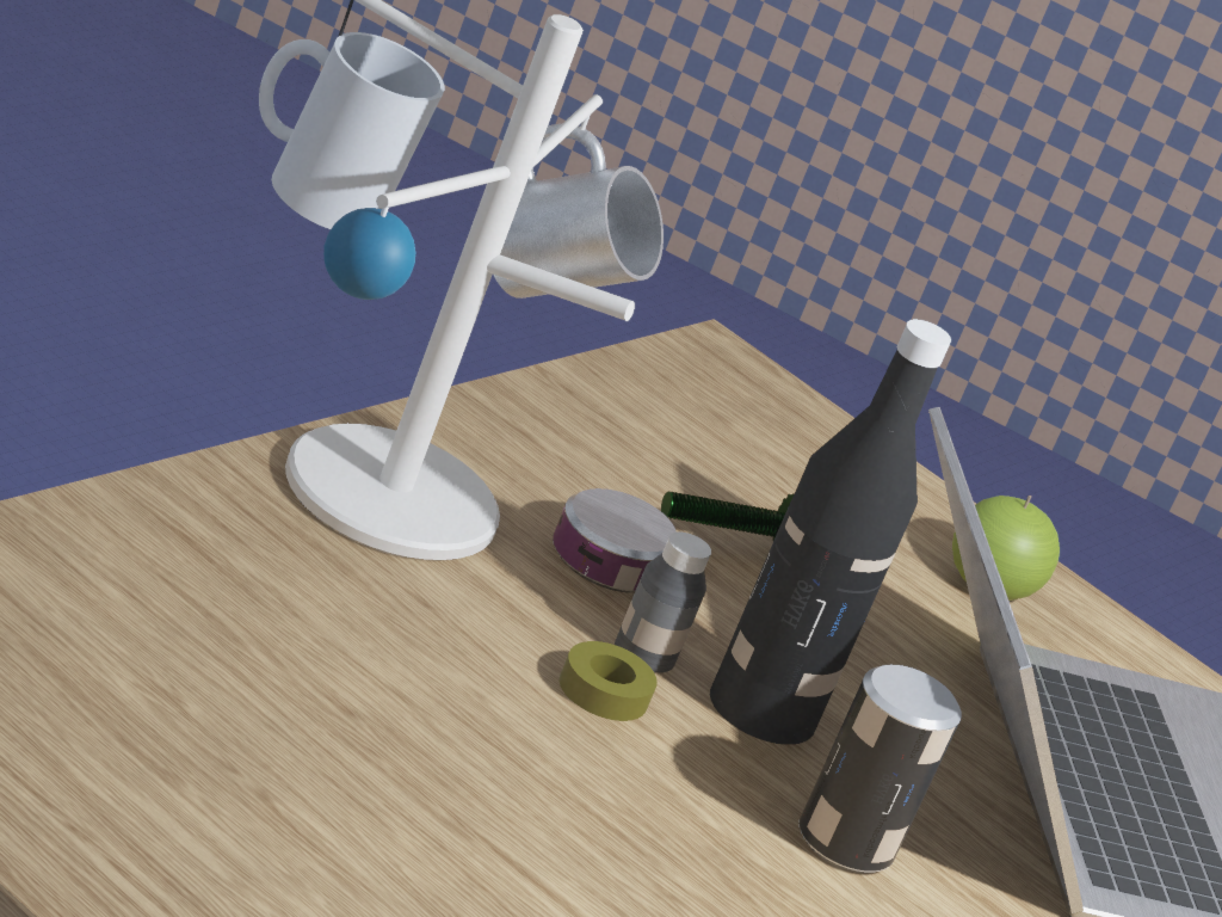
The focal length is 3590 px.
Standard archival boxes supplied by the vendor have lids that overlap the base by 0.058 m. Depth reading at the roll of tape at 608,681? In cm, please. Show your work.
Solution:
Real size ≈ 6.1 cm
Edges: (564, 663), (650, 698)
Size in pixels = √((650 − 564)² + (698 − 663)²) = 93 px
Distance = focal length × real size ÷ size in pixels = 3590 × 6.1 ÷ 93 = 235.5 cm
